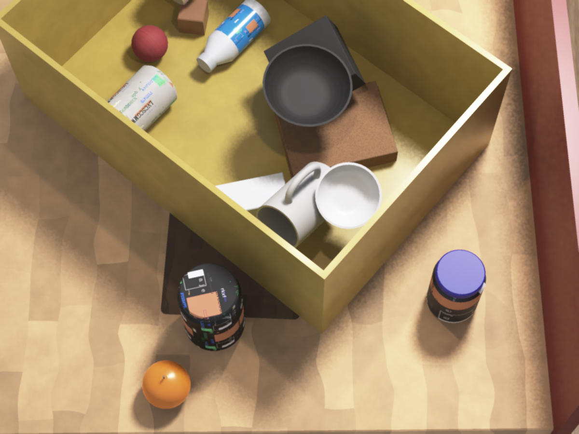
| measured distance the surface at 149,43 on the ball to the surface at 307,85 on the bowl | 27 centimetres |
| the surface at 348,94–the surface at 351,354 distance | 37 centimetres |
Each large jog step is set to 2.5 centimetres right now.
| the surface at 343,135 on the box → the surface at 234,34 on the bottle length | 23 centimetres |
